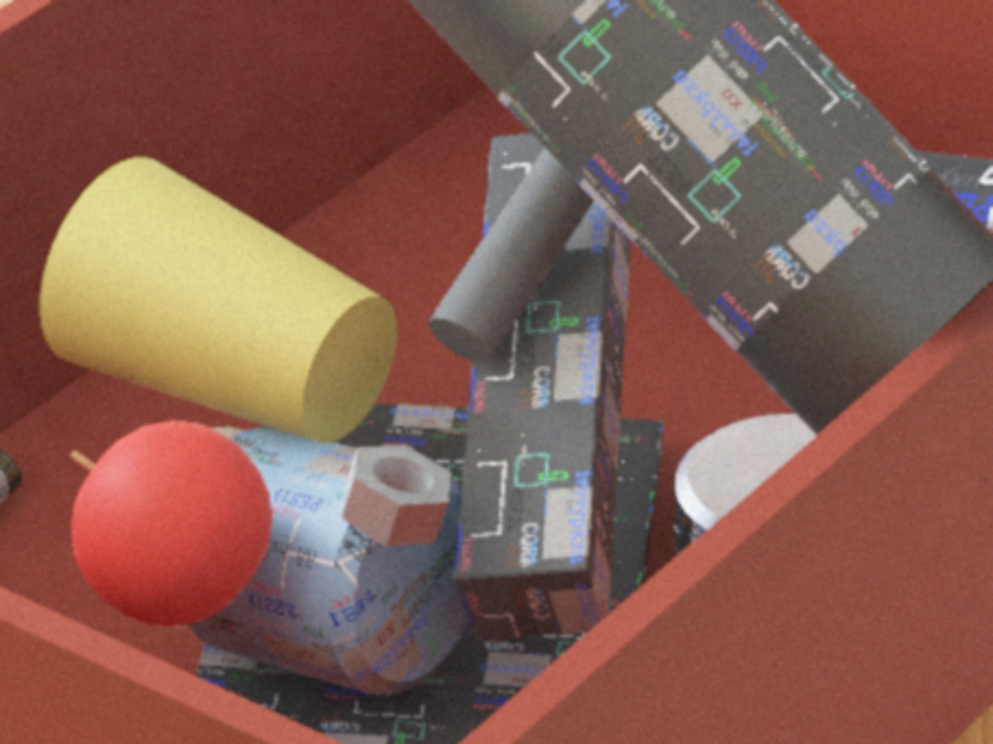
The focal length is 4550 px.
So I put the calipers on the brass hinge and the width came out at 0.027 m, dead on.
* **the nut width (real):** 0.03 m
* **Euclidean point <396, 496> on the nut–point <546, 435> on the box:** 0.08 m
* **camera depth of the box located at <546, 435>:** 1.54 m
